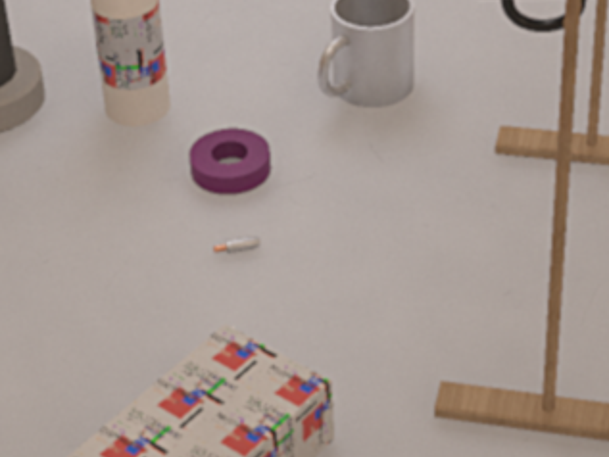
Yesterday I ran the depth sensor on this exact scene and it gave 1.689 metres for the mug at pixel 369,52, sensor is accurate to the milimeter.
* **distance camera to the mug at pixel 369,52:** 1.689 metres.
